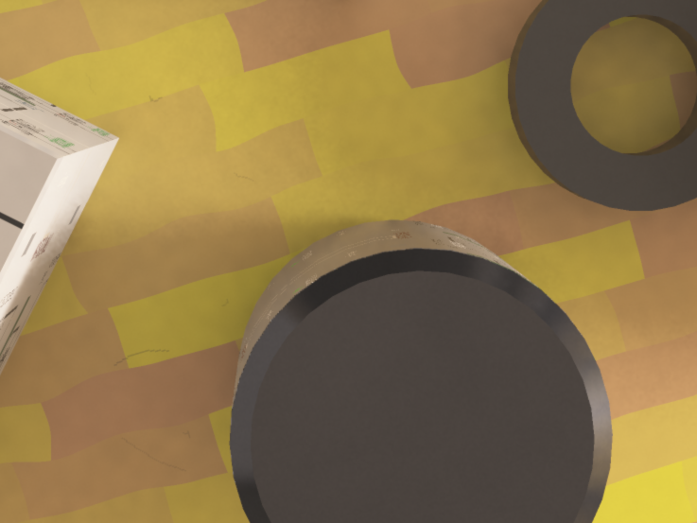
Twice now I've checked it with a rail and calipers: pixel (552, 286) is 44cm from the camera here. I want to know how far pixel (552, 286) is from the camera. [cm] 44cm, going by the figure you gave.
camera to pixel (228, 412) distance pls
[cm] It's 44cm away.
